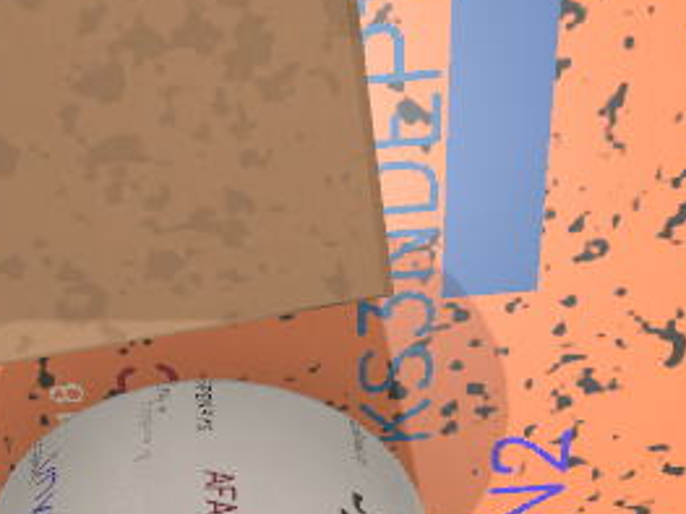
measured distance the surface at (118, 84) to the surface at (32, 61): 0.006 meters
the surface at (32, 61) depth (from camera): 0.084 meters
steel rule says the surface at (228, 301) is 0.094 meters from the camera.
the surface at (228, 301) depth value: 0.094 meters
